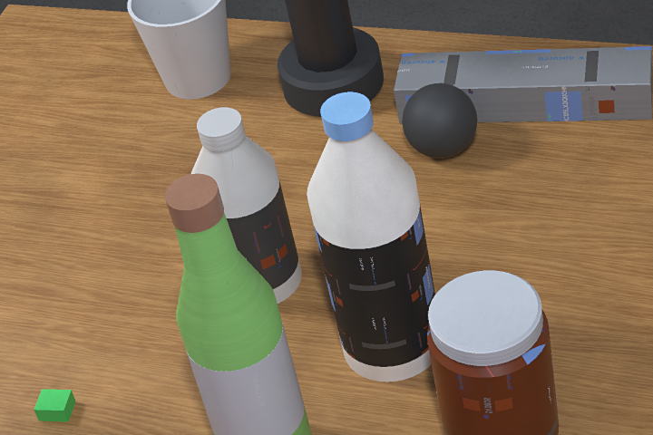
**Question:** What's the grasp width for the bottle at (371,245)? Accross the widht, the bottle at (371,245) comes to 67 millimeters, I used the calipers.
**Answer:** 67 millimeters wide.

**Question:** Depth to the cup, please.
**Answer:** The depth is 1301 millimeters.

